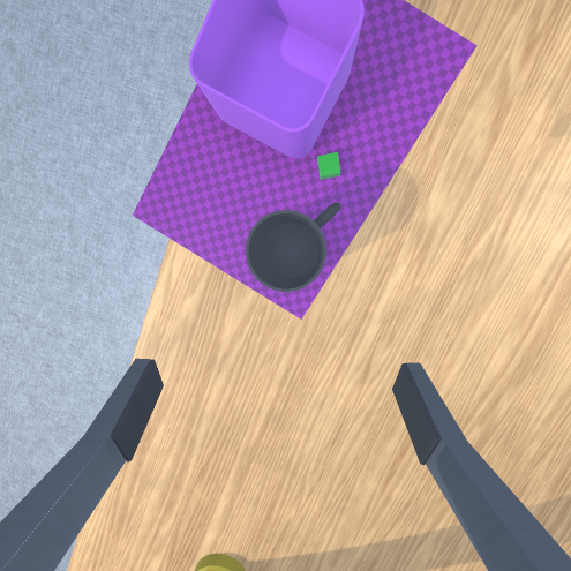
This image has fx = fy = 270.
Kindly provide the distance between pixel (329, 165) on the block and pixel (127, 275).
111.7 cm
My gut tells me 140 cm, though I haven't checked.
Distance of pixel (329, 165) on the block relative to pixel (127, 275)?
111.7 cm
